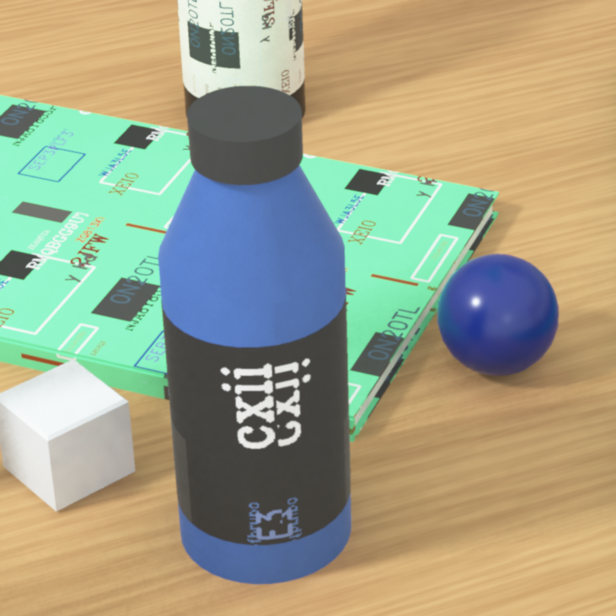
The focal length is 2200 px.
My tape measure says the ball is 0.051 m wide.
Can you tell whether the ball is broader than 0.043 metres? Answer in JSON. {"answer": true}
